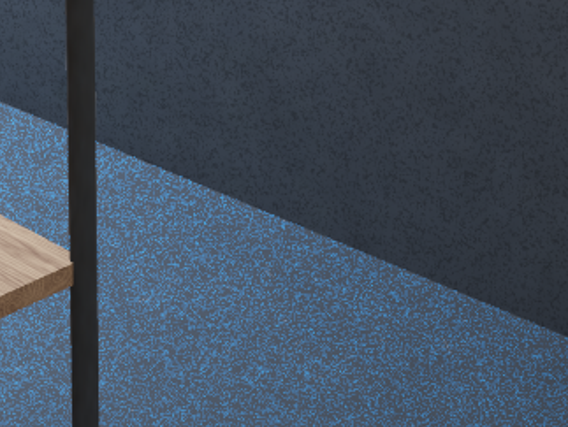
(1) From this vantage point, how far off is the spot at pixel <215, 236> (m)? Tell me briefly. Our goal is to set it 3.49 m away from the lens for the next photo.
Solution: 3 m from the camera.
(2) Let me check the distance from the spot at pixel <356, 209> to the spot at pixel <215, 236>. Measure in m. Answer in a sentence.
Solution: That's roughly 0.12 m.
